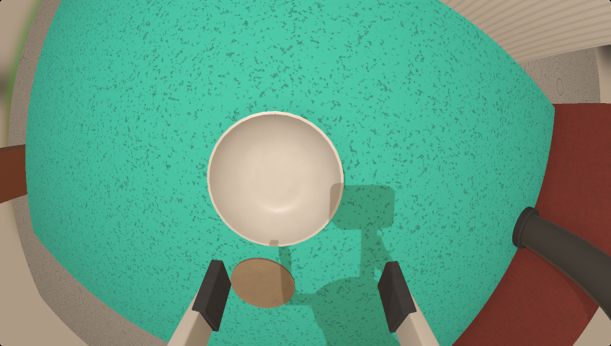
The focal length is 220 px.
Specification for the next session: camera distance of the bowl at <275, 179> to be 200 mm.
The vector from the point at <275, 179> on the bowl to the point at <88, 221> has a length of 404 mm.
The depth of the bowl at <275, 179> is 257 mm.
